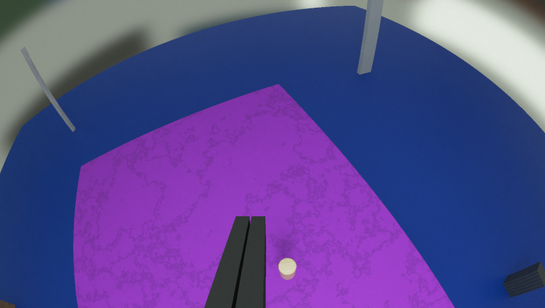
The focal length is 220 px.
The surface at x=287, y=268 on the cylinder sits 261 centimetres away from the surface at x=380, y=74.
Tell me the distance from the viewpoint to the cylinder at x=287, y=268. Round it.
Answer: 28 centimetres.
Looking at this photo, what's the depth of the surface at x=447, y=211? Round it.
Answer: 118 centimetres.
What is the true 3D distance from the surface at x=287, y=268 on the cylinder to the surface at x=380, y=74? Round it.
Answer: 261 centimetres.
